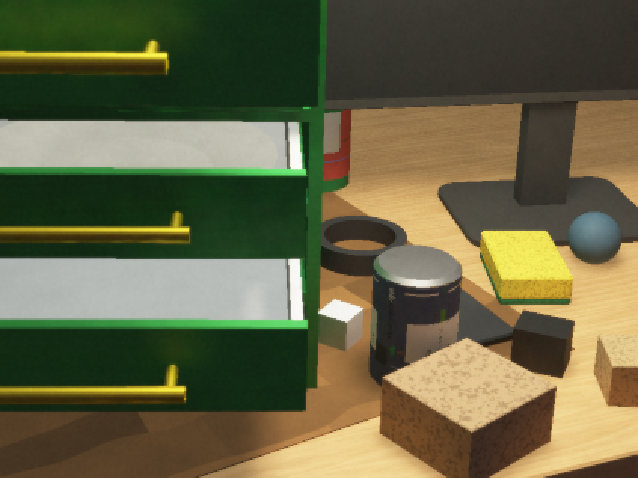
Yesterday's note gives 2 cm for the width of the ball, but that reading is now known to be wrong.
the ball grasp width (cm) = 5.5
